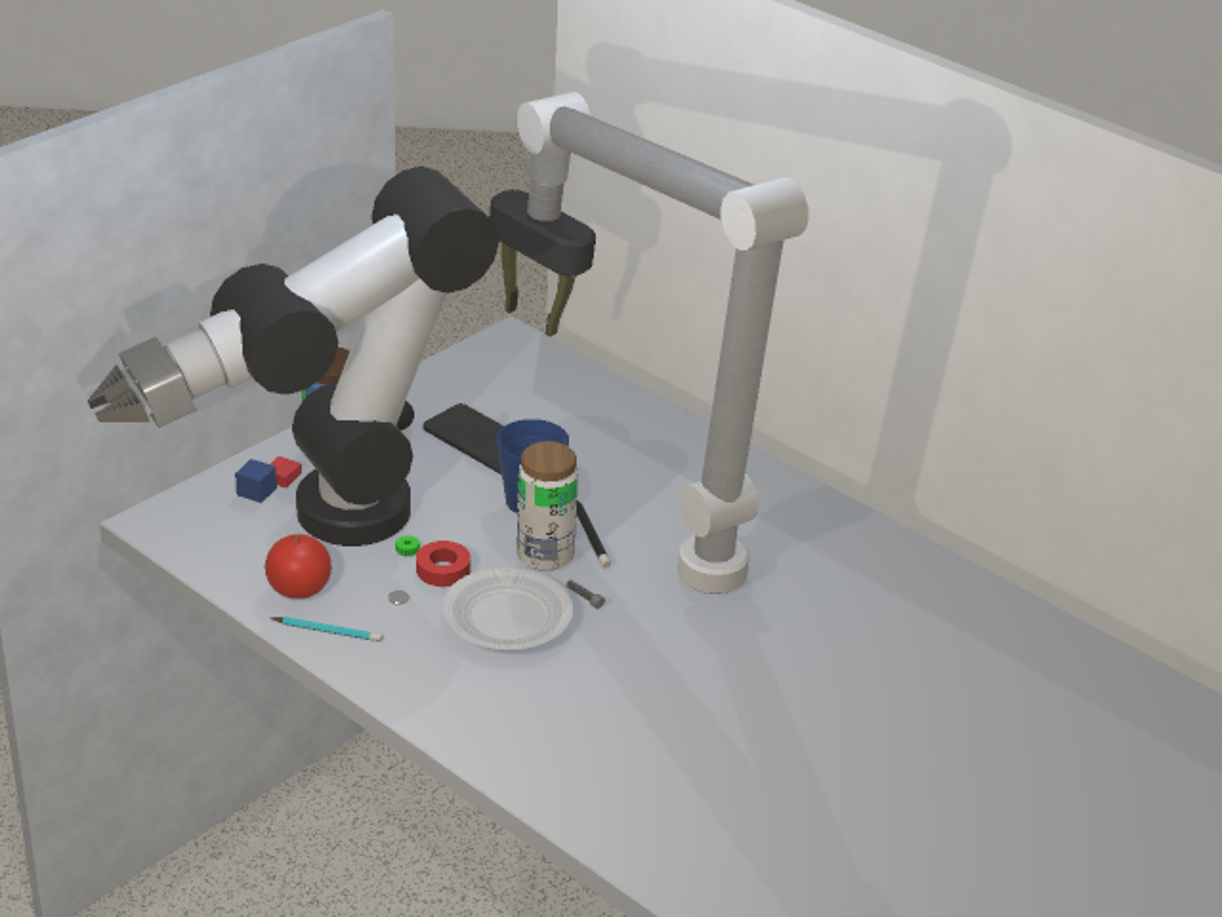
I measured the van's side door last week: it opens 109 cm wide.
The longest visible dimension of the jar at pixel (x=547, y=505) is 15 cm.
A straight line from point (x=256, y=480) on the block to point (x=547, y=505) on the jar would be 37 cm long.
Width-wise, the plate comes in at 14 cm.
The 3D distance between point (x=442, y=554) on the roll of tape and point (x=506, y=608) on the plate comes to 12 cm.
